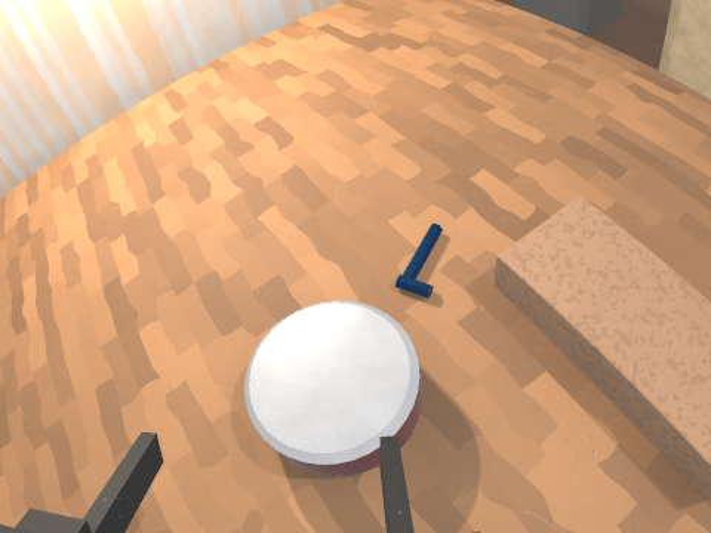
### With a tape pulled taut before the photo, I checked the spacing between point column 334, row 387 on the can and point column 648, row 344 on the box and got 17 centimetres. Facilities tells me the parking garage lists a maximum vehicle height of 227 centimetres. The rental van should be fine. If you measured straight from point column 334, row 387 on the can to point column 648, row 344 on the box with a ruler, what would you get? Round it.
From what you told me, 17 centimetres.

